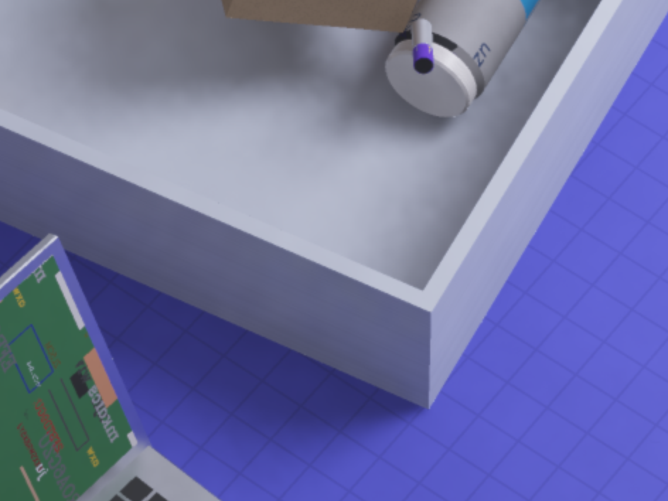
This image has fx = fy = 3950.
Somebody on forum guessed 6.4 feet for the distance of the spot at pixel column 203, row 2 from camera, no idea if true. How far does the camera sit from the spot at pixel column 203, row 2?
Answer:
about 9.4 feet
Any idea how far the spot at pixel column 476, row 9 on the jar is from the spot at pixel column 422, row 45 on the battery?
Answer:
about 0.2 feet
